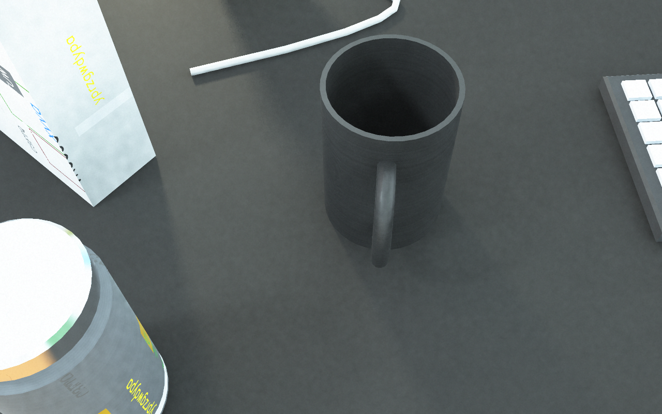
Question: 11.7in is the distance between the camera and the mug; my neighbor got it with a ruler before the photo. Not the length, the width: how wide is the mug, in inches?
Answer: 2

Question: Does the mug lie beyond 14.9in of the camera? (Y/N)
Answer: N.

